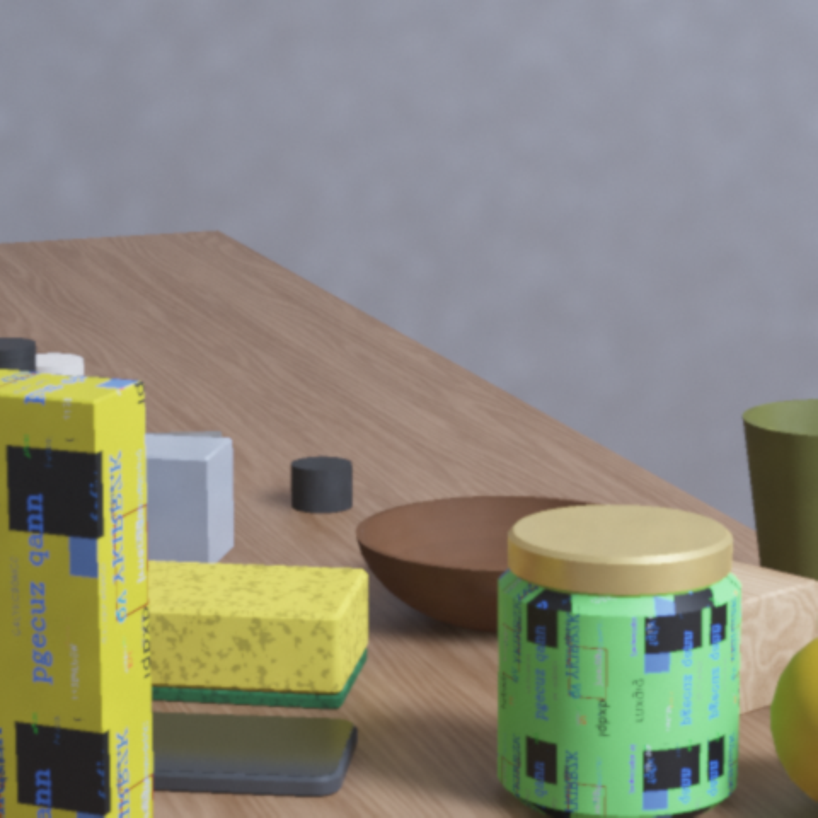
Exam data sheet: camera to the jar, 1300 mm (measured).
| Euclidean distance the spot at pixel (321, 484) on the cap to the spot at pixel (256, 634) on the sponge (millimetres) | 387 |
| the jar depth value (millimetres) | 1300 |
